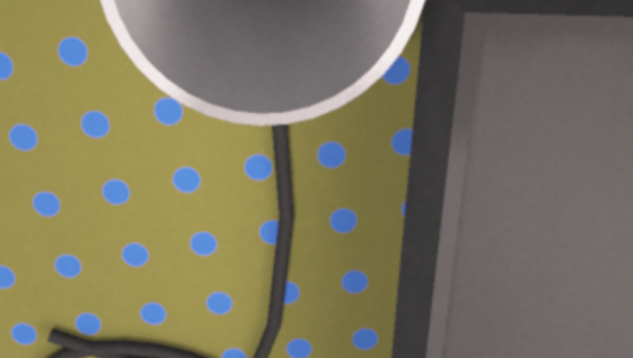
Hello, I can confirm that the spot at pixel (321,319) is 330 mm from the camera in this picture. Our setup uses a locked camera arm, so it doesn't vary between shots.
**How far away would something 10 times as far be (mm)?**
3300 millimeters

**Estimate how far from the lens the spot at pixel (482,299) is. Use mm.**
About 324 millimeters

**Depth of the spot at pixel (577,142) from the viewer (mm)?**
About 298 millimeters

